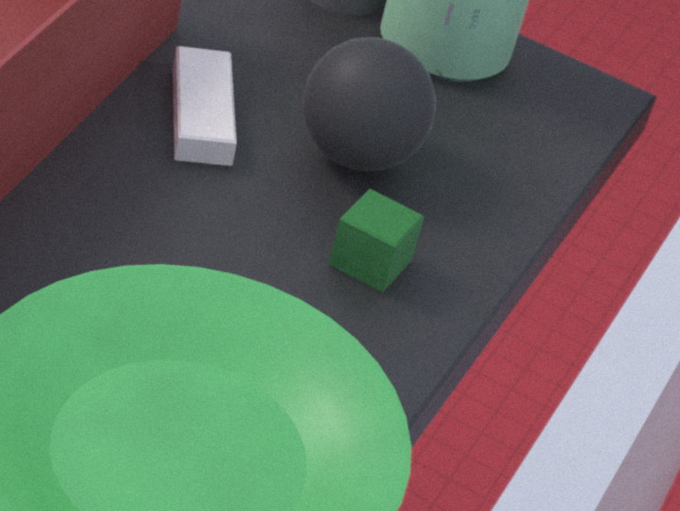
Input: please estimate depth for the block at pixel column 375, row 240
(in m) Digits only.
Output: 0.818
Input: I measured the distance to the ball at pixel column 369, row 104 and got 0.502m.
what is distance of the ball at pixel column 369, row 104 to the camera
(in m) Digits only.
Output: 0.502
